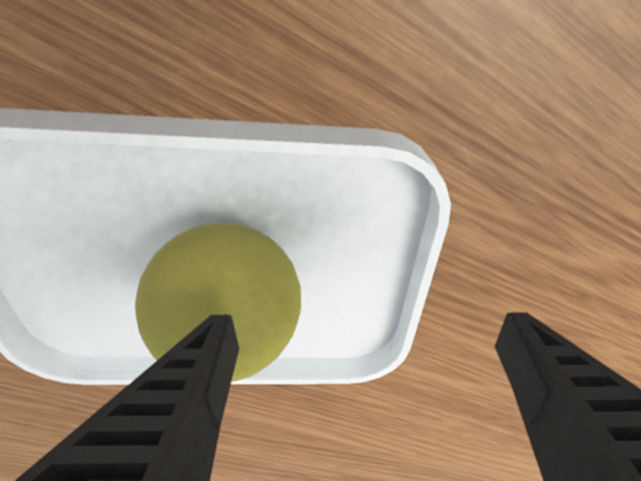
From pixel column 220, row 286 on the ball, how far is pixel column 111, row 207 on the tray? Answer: about 78 millimeters
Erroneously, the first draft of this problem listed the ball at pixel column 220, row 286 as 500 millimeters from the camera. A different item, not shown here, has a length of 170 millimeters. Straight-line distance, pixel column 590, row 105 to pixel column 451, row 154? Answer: about 58 millimeters
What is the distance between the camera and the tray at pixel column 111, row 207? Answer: about 174 millimeters
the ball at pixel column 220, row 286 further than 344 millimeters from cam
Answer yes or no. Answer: no
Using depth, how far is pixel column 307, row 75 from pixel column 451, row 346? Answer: about 189 millimeters
